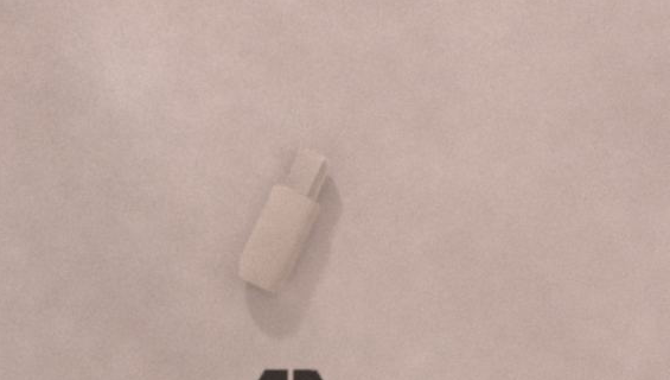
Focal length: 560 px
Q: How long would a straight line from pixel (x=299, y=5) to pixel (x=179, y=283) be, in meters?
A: 0.108 metres.
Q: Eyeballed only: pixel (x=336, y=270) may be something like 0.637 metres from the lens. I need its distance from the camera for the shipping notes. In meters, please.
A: 0.196 metres.
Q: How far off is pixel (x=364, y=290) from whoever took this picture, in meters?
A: 0.197 metres.
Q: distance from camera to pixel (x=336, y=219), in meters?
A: 0.198 metres.
